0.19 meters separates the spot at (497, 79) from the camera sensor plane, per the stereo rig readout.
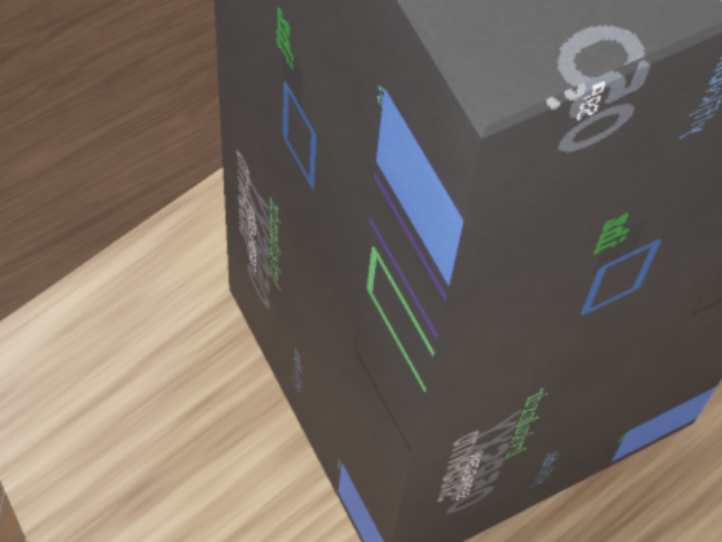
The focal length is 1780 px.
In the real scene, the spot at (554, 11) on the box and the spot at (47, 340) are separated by 0.21 meters, point to point.
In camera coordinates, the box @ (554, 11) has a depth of 0.19 meters.
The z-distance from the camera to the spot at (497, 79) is 0.19 meters.
